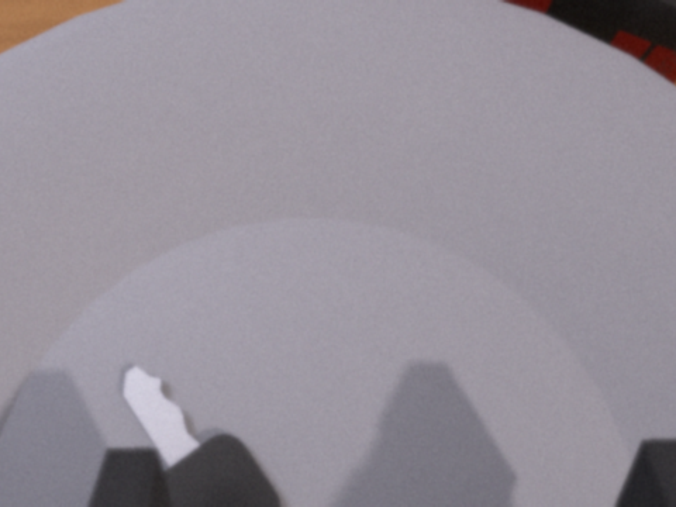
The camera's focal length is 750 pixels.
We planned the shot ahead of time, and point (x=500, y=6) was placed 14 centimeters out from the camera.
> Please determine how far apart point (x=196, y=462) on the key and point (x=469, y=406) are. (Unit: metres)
0.049
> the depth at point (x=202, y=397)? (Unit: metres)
0.134
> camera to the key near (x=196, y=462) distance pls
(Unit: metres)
0.128
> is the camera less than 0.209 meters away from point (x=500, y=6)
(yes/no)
Yes.
